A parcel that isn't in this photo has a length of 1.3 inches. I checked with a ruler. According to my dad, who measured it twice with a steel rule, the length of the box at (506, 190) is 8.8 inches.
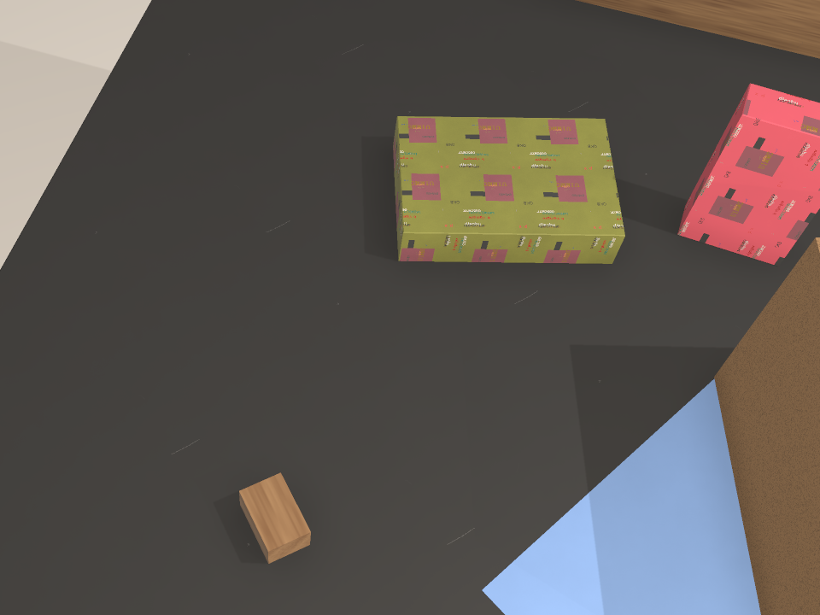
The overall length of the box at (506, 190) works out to 8.8 inches.
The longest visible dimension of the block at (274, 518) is 2.6 inches.
